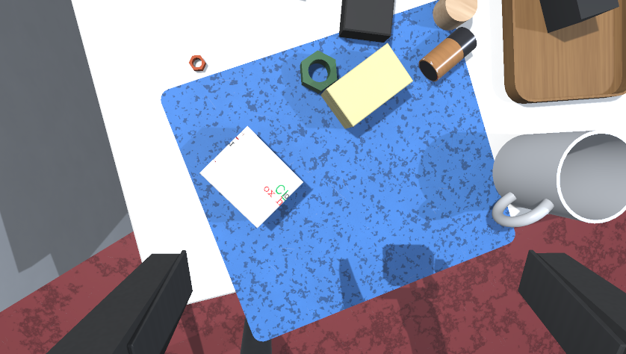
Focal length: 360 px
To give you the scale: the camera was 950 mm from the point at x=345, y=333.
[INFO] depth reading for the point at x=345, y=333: 950 mm
